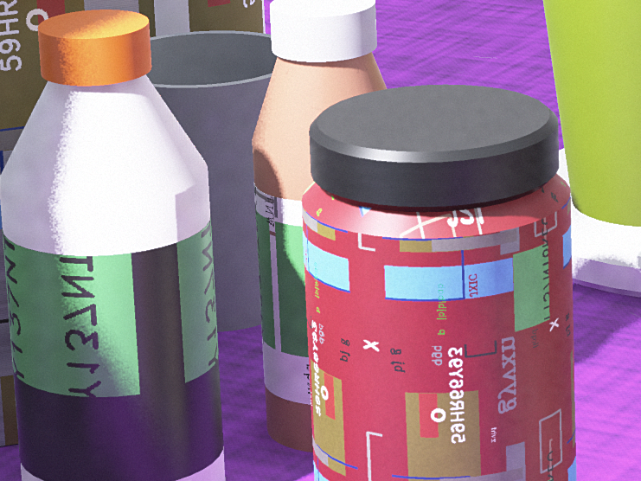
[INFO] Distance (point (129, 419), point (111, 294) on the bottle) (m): 0.04
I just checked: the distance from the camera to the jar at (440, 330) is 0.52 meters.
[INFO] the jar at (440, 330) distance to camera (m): 0.52
